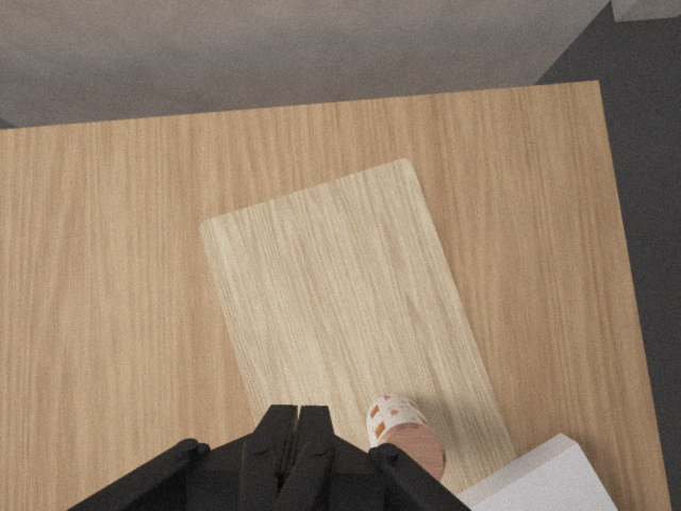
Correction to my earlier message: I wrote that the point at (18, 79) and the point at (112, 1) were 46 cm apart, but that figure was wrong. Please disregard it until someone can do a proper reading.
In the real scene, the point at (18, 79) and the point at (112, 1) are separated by 25 cm, point to point.
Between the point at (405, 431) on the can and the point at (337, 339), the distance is 16 cm.
